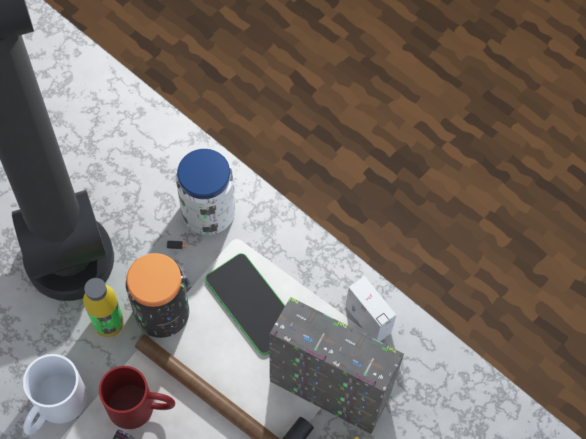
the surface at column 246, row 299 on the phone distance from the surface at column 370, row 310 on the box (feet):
0.7
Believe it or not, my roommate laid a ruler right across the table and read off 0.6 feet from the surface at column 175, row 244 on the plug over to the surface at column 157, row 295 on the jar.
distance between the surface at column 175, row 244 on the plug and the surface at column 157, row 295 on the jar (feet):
0.6
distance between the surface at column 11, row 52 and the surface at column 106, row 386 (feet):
1.6
